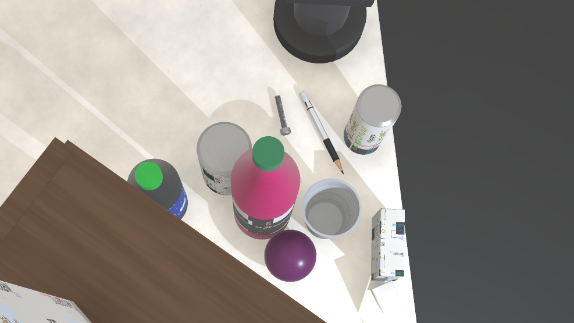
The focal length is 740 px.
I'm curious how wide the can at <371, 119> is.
about 5 centimetres
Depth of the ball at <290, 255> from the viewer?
about 91.5 centimetres
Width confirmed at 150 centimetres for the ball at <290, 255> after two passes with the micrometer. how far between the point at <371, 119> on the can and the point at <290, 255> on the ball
about 19.2 centimetres
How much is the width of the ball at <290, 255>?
That 150 centimetres doesn't fit this picture. I'd estimate 6.4 centimetres.
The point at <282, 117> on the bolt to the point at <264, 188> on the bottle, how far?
about 26.6 centimetres
